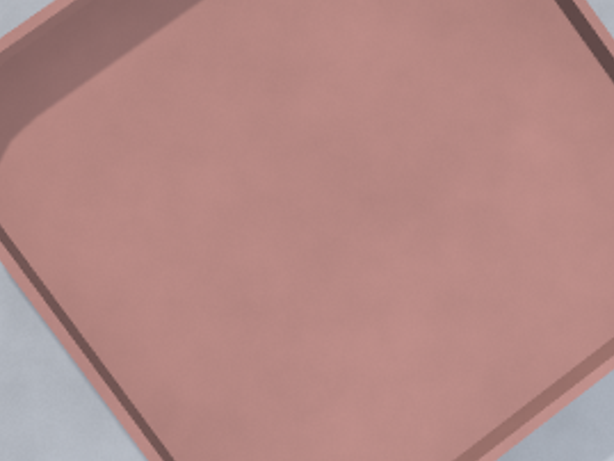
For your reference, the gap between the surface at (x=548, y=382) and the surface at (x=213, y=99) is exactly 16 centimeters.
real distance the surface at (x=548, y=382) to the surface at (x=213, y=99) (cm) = 16
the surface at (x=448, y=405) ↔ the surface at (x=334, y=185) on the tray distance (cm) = 9
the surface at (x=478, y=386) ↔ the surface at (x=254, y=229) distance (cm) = 10
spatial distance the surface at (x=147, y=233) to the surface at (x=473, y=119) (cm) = 13
